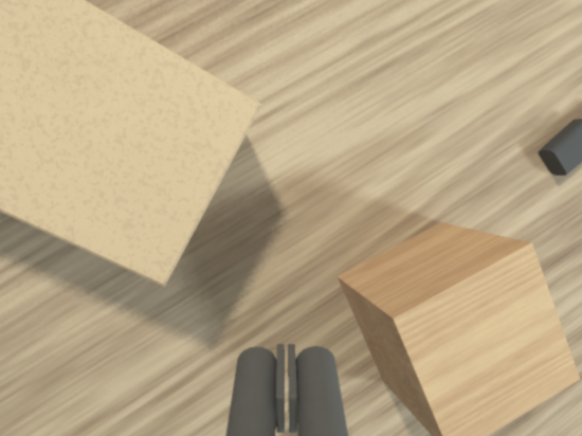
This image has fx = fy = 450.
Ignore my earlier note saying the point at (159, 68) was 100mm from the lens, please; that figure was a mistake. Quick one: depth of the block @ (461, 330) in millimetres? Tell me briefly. Depth: 145mm.
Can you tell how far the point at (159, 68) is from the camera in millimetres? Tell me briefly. Close to 115mm.
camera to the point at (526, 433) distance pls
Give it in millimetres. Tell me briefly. Looks like 221mm.
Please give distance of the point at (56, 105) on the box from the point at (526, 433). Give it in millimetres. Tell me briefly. 243mm
